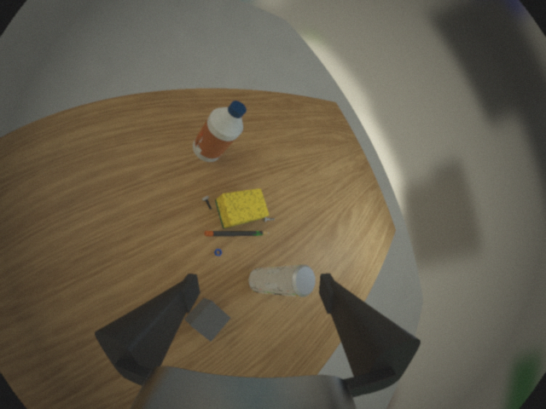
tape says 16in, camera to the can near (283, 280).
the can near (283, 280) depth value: 16in
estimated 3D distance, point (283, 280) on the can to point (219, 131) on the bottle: 14in
